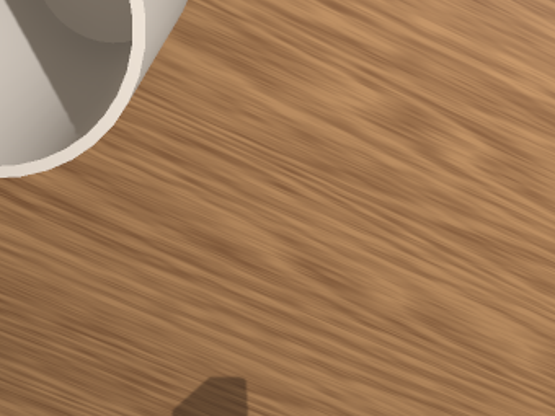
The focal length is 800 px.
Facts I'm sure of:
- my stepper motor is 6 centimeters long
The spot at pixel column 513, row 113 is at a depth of 28 centimeters.
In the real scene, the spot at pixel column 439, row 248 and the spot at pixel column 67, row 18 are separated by 16 centimeters, point to point.
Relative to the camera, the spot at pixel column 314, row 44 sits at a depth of 28 centimeters.
